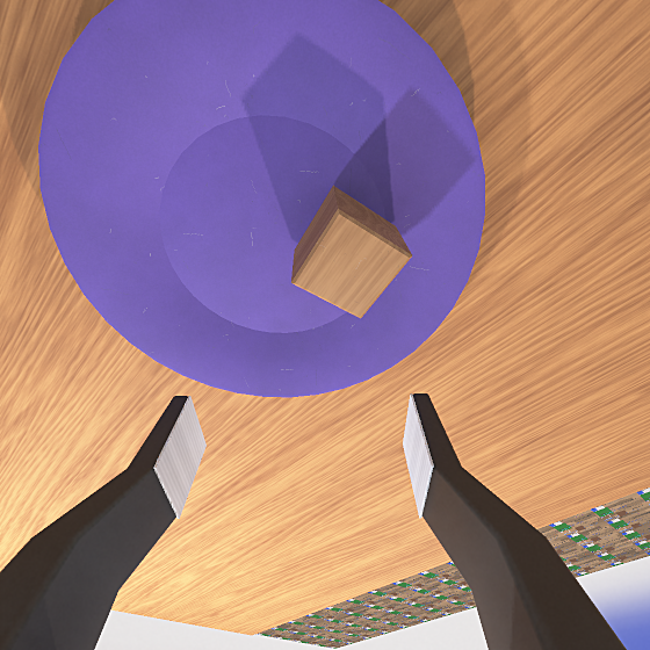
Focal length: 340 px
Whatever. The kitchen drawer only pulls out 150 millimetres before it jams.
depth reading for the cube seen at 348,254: 148 millimetres
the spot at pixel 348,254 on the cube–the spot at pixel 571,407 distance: 264 millimetres
